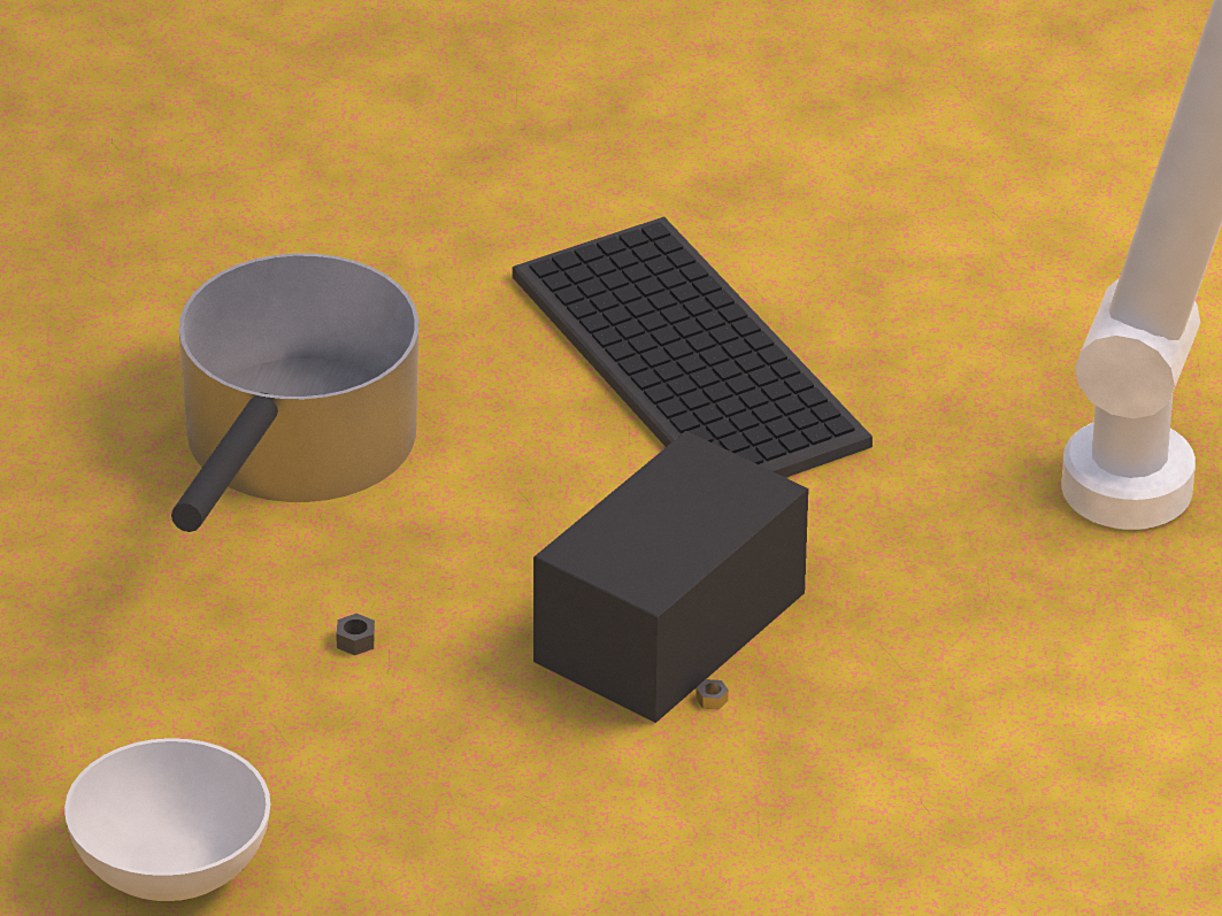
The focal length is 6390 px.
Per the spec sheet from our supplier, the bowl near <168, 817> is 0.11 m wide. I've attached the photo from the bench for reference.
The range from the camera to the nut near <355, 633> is 3.66 m.
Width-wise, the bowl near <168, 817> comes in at 0.11 m.
